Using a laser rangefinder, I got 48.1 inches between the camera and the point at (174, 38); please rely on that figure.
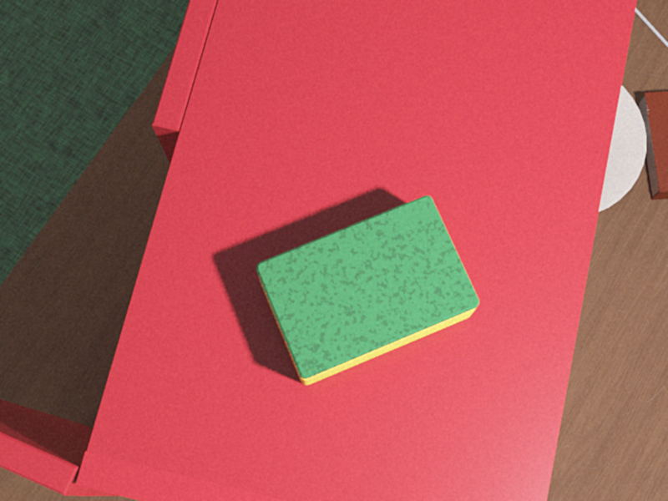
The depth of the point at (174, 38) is 48.1 inches.
